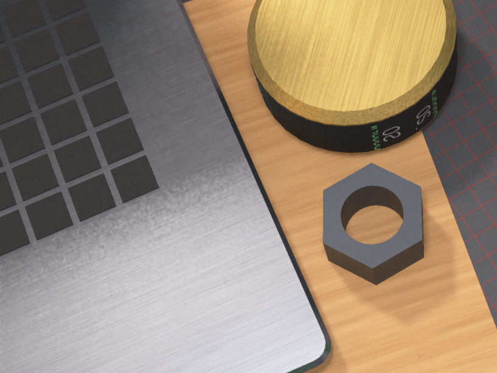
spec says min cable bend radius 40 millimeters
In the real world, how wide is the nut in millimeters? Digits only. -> 39
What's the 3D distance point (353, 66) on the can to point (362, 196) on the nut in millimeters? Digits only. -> 51
